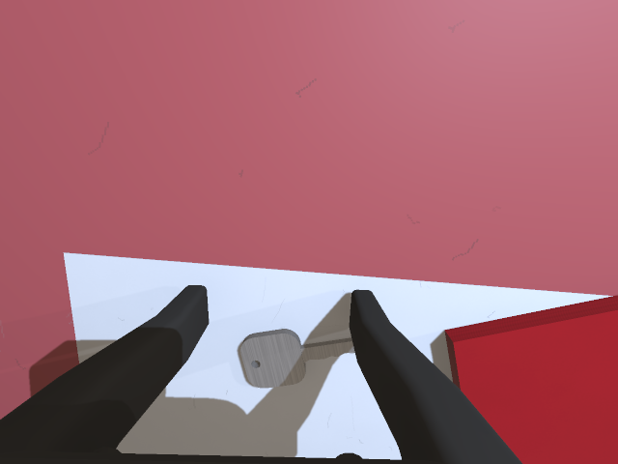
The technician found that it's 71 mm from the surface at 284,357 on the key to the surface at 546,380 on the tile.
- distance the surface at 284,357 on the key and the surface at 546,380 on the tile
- The stated value is 71 mm.
